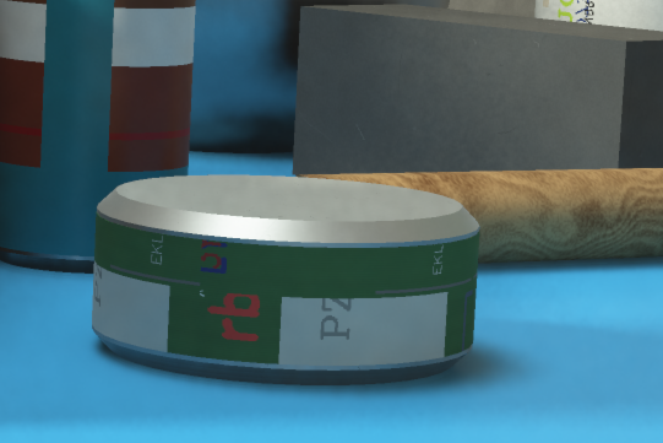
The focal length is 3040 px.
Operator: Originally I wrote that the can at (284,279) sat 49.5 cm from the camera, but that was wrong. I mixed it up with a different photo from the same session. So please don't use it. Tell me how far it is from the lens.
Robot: Roughly 63.5 cm from the viewpoint.
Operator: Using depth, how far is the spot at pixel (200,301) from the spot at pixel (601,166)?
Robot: It comes to 31.1 cm.
